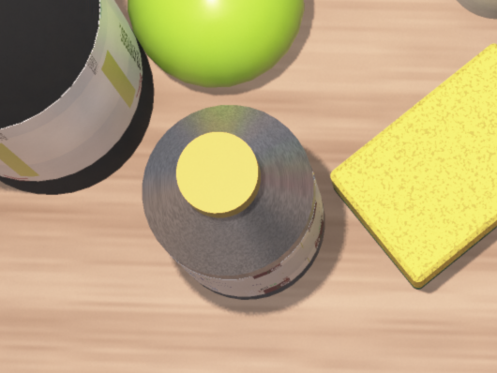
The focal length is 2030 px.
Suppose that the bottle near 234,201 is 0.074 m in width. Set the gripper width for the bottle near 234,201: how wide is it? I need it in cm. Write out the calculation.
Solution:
True size = 7.4 cm (given)
No estimate is needed, so the answer is 7.4 cm.
